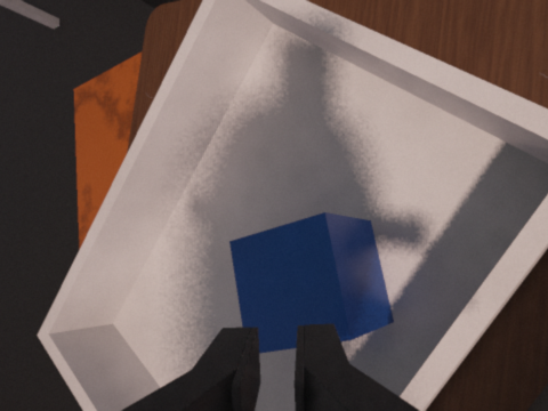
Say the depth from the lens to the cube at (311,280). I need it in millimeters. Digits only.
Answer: 160
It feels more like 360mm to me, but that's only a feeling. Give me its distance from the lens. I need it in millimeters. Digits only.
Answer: 160
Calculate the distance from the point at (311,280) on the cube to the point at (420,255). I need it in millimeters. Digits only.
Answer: 56
